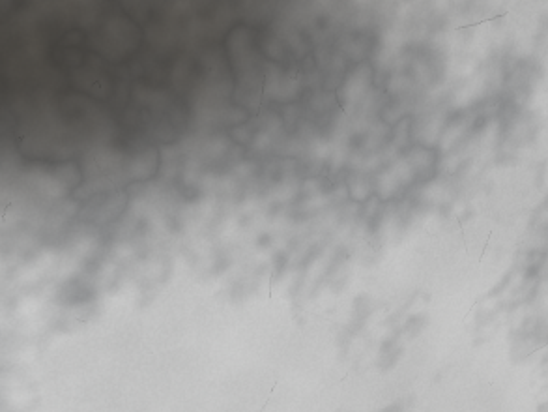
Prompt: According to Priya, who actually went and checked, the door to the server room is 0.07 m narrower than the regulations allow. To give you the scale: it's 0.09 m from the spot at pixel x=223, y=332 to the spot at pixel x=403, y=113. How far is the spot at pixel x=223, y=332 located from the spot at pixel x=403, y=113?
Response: 0.09 m.

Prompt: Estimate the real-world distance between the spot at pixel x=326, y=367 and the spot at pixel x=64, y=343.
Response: About 0.1 m.

